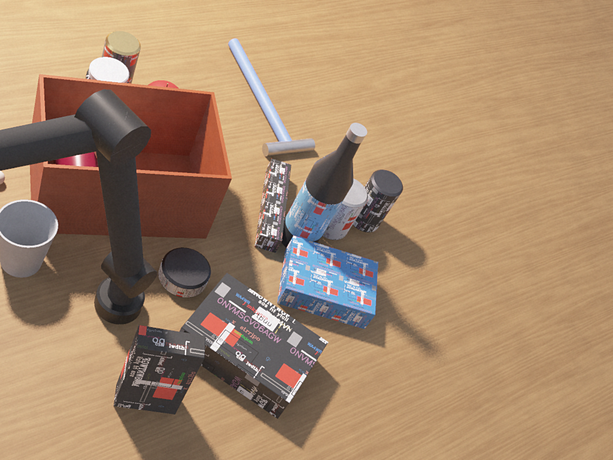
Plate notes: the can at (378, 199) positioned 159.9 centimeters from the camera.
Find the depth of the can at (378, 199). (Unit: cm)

159.9 centimeters.

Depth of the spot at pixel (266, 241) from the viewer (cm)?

154.1 centimeters.

